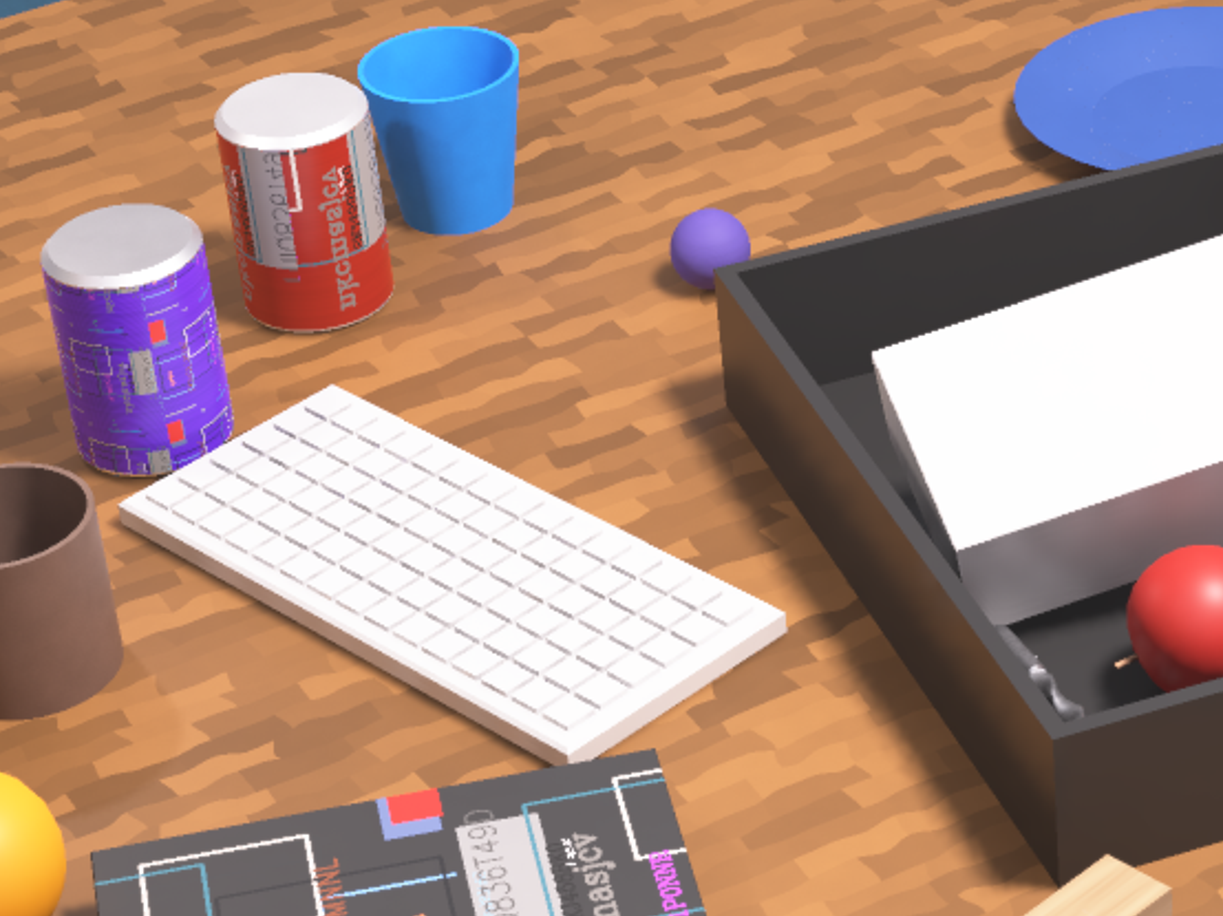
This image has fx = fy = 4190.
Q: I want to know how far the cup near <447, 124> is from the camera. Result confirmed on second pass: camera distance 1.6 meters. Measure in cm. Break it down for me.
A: Depth ~ 160.0 cm, as given
No estimate is needed, so the answer is 160.0 cm.
